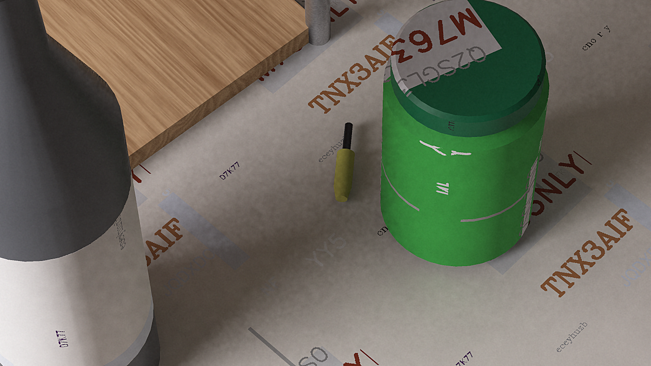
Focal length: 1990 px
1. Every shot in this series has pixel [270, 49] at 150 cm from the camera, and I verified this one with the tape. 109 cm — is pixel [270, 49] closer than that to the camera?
no
